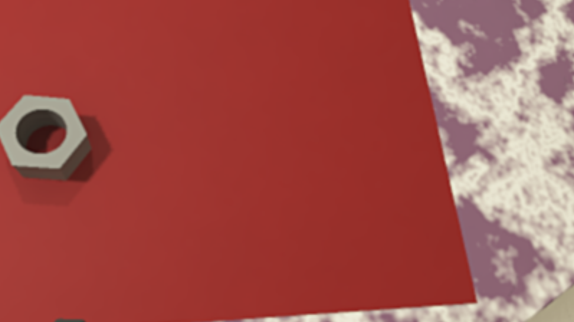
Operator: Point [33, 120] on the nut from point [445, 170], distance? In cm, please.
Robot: 24.7 cm
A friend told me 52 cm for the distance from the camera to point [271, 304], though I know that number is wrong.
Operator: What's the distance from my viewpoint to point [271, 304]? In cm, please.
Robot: 23.1 cm
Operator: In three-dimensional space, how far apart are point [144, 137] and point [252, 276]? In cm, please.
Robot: 9.9 cm
